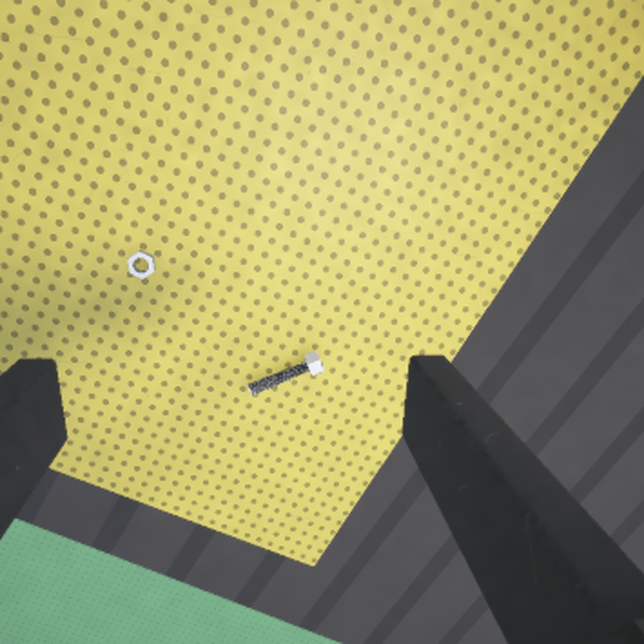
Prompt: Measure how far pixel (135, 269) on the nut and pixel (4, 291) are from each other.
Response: The straight-line distance between pixel (135, 269) on the nut and pixel (4, 291) is 7.3 cm.

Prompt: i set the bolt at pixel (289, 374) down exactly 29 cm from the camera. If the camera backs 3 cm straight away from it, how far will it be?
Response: That would be 32 cm.

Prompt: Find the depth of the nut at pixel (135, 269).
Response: The camera sees the nut at pixel (135, 269) at a depth of 26 cm.

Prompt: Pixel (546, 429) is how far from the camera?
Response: The camera is separated from pixel (546, 429) by 34.4 cm.

